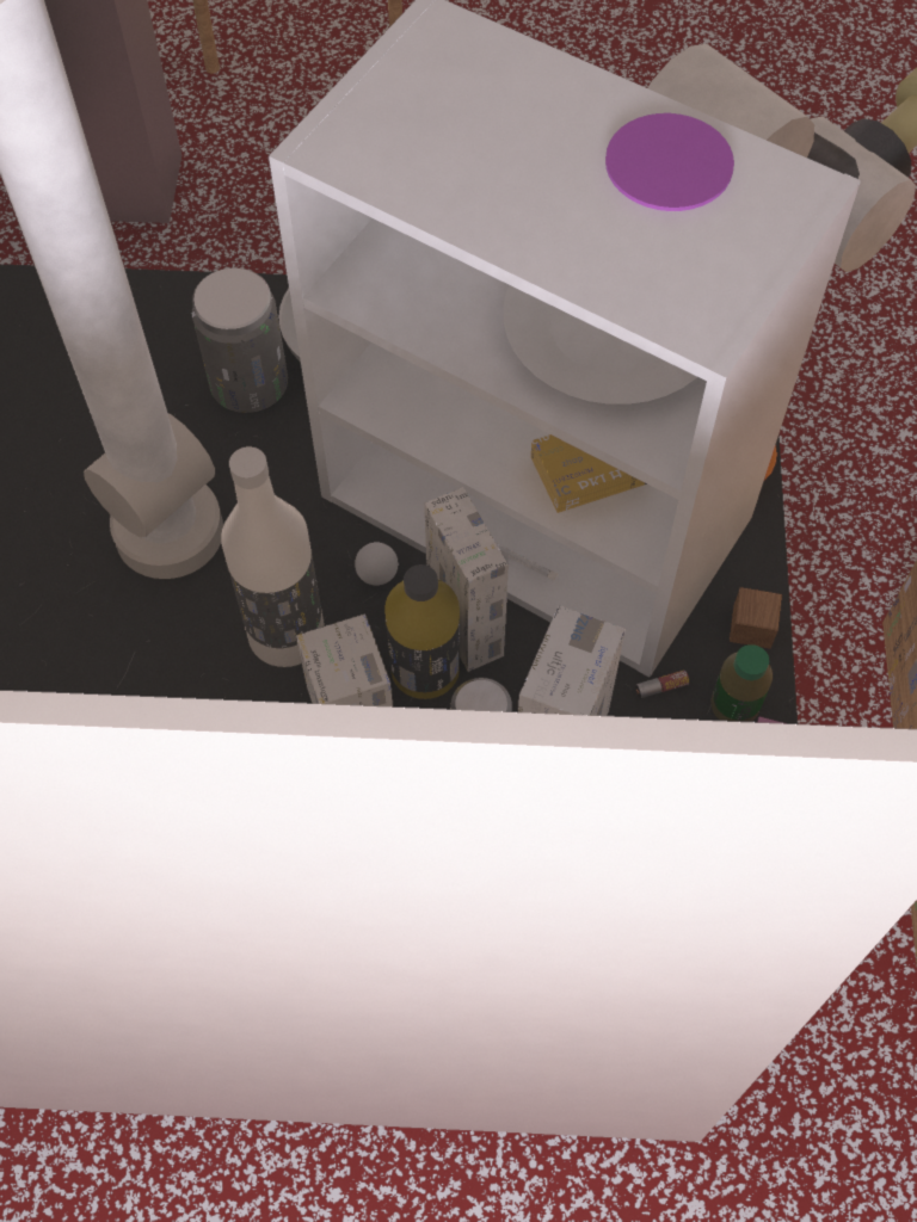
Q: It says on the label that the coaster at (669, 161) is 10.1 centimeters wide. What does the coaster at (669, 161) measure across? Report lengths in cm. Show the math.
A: Physical size ≈ 10.1 cm (your figure)
There's nothing to calculate: the width is 10.1 cm.
